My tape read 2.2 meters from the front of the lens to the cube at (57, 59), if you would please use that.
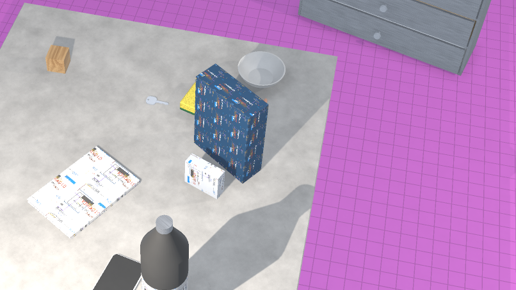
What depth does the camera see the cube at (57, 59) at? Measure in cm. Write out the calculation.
Distance from the camera ≈ 220.0 cm (your figure)
There's nothing to calculate: the depth is 220.0 cm.
